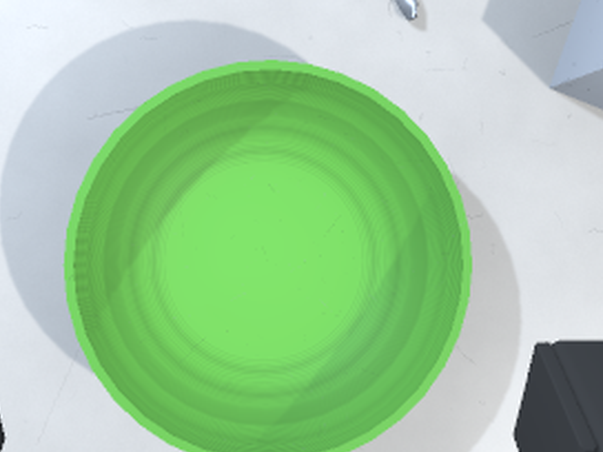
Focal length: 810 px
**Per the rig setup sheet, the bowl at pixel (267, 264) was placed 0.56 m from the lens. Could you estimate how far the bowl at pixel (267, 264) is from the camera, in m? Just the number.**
0.56

